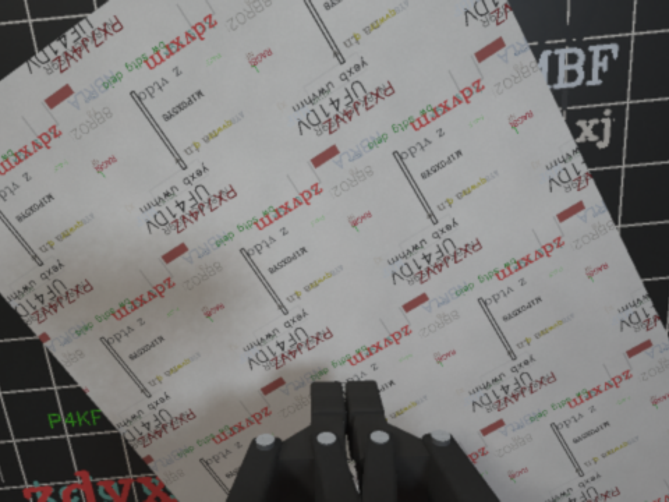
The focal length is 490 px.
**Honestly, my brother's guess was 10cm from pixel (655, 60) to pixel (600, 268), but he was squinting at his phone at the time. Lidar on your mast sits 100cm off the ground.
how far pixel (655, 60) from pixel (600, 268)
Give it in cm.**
7.5cm

